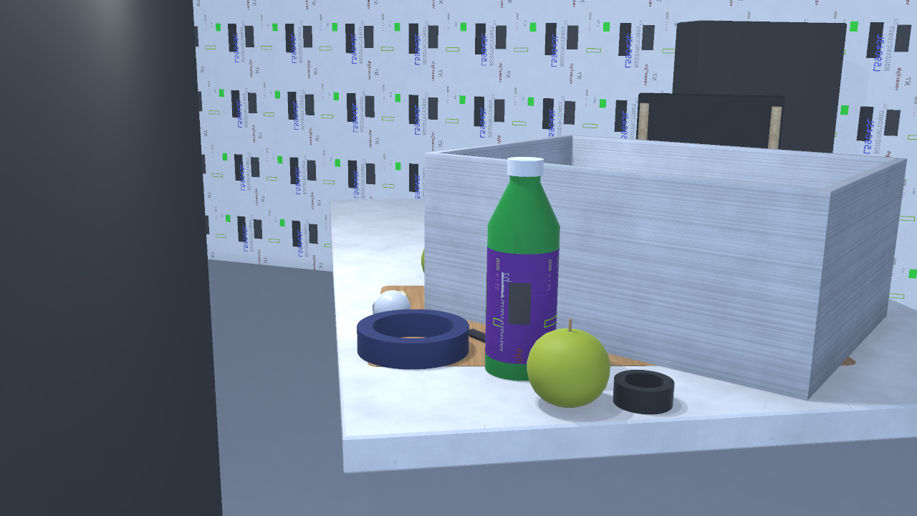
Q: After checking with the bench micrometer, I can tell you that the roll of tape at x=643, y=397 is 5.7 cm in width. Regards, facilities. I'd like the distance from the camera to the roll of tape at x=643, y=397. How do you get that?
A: Actual span = 5.7 cm, as given
Opposite edges: (613, 389), (674, 394)
Apparent span = sqrt((674 - 613)^2 + (394 - 389)^2) = 61 px
Focal length: about 850 px
Distance = focal length * actual span / apparent span = 850 * 5.7 / 61 = 79.4 cm
